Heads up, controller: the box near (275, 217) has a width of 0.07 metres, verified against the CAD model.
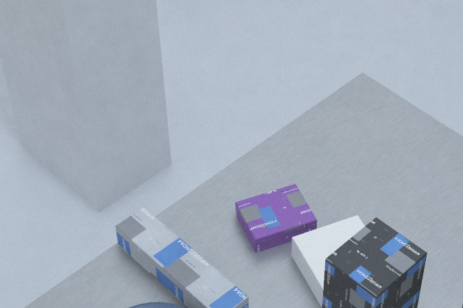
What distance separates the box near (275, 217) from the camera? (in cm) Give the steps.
Actual size ≈ 7.0 cm, as given
Edges: (243, 228), (308, 206)
Size in pixels = √((308 - 243)² + (228 - 206)²) = 69 px
Focal length ≈ 1070 px
Depth = focal length × actual size / size in pixels = 1070 × 7.0 / 69 = 108.6 cm
